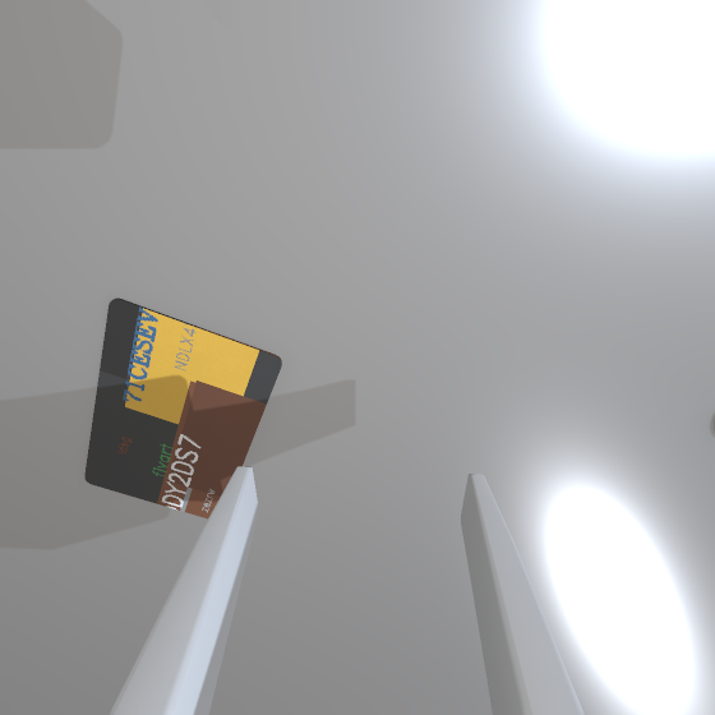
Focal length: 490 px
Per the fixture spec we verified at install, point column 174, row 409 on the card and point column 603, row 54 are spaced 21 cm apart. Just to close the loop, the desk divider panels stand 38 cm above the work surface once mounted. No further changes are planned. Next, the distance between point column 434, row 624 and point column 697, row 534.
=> 16.2 cm
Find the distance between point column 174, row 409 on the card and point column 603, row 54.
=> 21 cm
